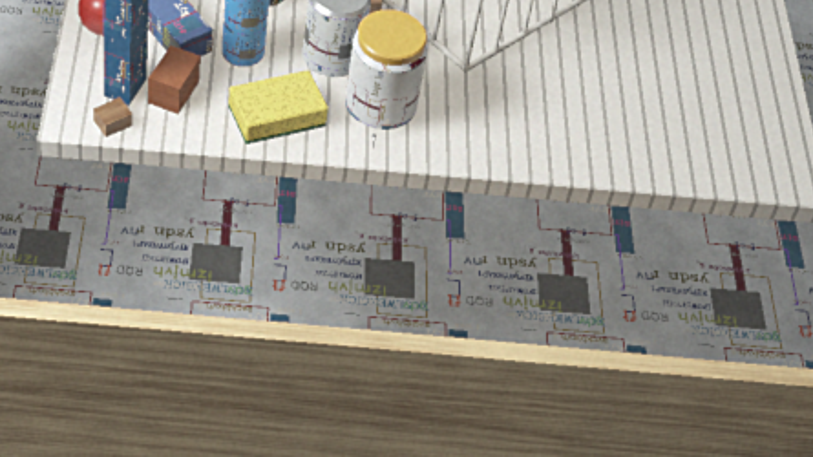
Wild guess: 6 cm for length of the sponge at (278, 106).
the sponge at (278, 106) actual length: 11 cm
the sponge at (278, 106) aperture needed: 7 cm
